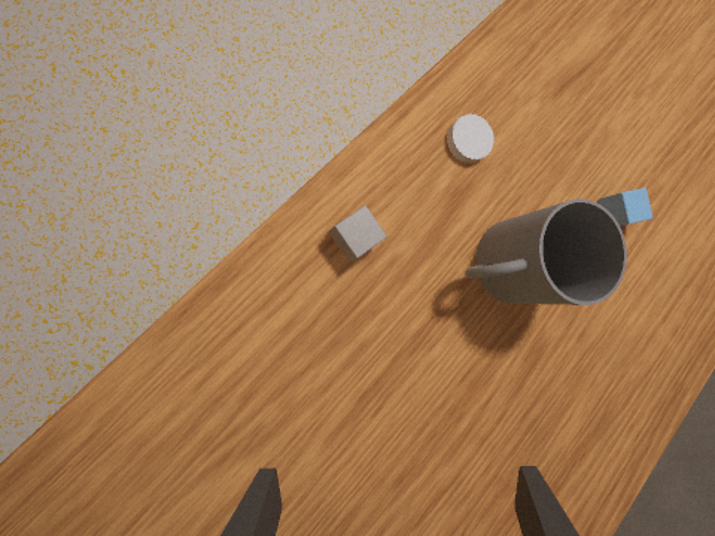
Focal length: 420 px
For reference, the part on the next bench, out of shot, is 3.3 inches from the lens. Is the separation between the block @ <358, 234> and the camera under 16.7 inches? yes
